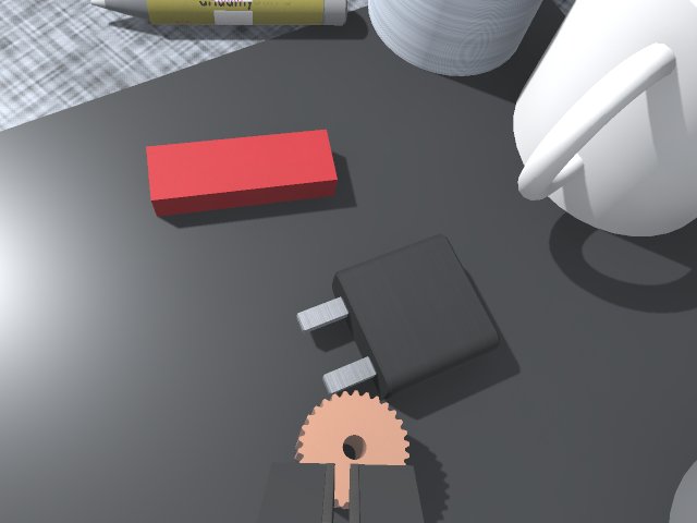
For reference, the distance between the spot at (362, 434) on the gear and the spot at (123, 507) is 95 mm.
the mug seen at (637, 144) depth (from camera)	247 mm
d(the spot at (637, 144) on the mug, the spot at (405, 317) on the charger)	119 mm
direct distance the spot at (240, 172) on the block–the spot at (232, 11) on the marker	96 mm
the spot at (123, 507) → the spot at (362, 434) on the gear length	95 mm
